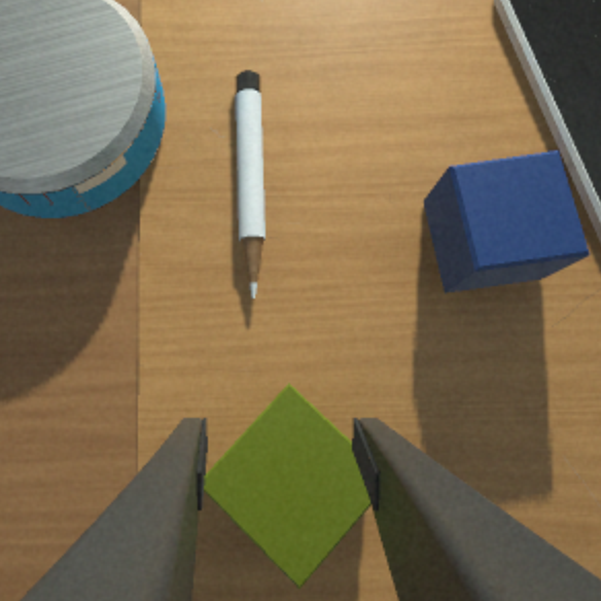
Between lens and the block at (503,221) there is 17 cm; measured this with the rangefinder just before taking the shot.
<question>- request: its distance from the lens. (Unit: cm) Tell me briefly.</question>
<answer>The depth at the block at (503,221) is 17 cm.</answer>
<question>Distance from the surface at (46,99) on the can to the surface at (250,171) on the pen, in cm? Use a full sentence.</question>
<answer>The direct distance between the surface at (250,171) on the pen and the surface at (46,99) on the can works out to 6.3 cm.</answer>
